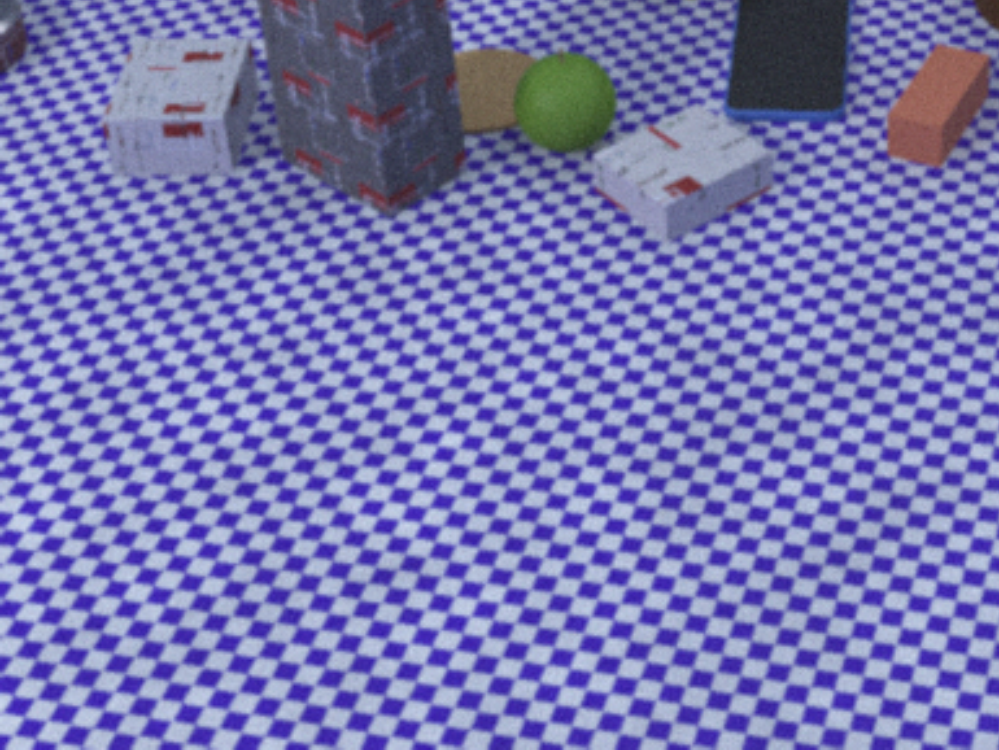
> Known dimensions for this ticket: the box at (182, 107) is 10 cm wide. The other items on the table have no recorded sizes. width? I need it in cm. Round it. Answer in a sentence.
The box at (182, 107) has a width of 10 cm.
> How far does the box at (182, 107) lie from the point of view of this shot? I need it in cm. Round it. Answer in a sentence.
Seen from the camera, the box at (182, 107) lies at a depth of 175 cm.
